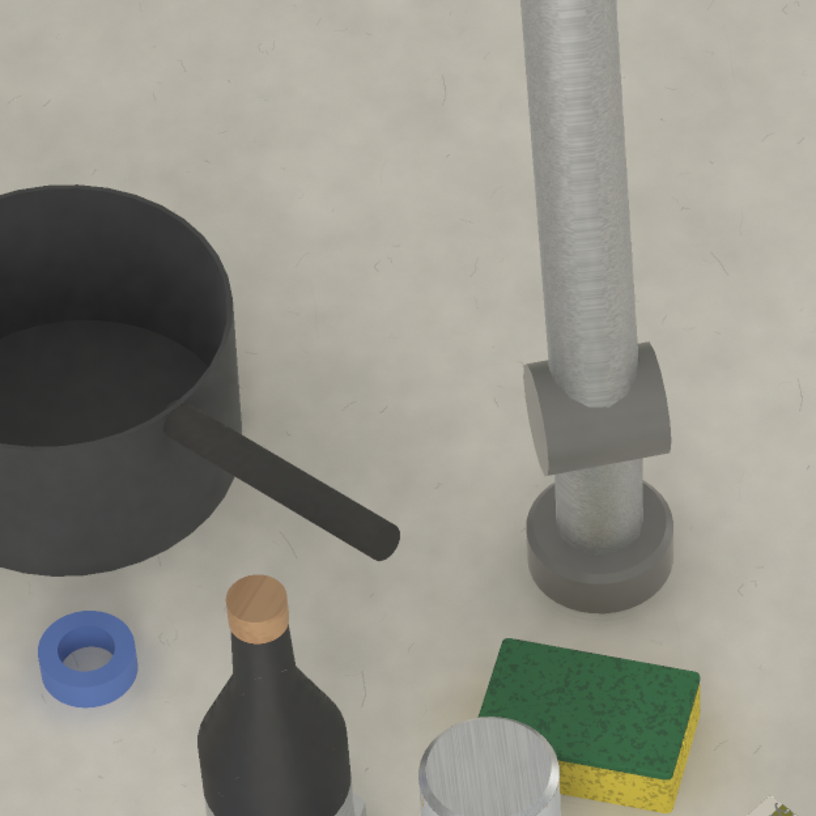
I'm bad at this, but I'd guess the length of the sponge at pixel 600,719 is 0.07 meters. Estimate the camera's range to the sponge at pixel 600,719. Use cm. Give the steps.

Actual size ≈ 11.8 cm
Endpoints: (481, 705), (691, 744)
Apparent size = √((691 - 481)² + (744 - 705)²) = 214 px
Focal length ≈ 4930 px
Depth = focal length · actual size / apparent size = 4930 · 11.8 / 214 = 271.8 cm
